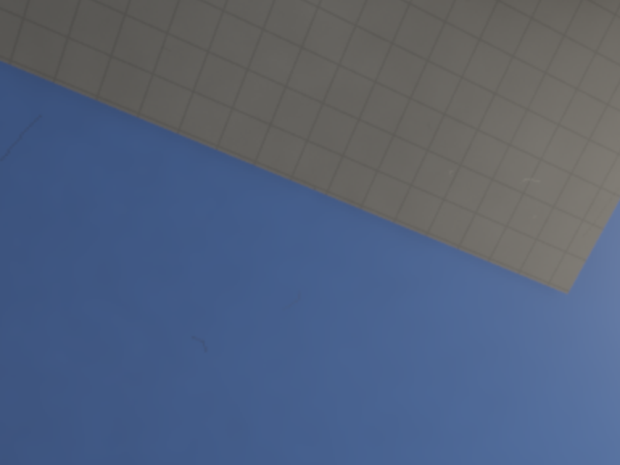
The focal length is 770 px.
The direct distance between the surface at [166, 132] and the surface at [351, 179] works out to 60 millimetres.
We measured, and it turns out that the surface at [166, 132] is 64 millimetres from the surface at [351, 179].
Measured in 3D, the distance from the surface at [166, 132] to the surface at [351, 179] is 64 millimetres.
